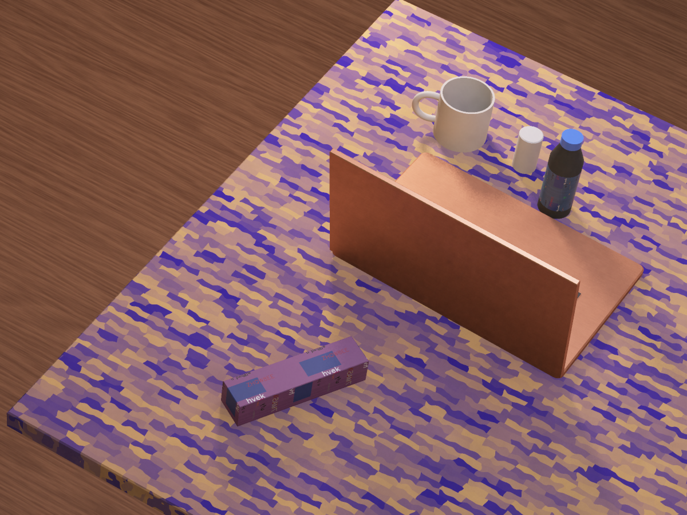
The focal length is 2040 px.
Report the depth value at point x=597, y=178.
about 9.5ft
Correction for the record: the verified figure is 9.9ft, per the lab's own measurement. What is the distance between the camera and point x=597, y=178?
9.9ft
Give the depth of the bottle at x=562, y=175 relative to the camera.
about 9.5ft
